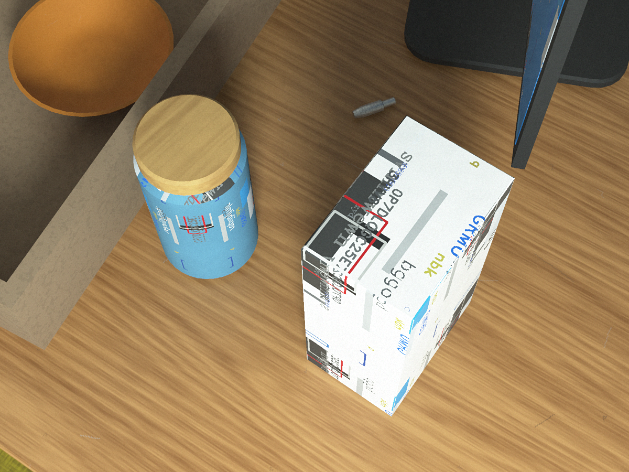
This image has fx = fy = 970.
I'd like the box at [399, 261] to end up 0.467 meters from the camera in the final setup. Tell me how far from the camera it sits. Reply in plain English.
The depth is 0.478 meters.
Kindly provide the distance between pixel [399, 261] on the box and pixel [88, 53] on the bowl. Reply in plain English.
0.369 meters
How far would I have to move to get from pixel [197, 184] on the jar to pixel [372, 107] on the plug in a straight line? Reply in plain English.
Somewhere around 0.21 meters.
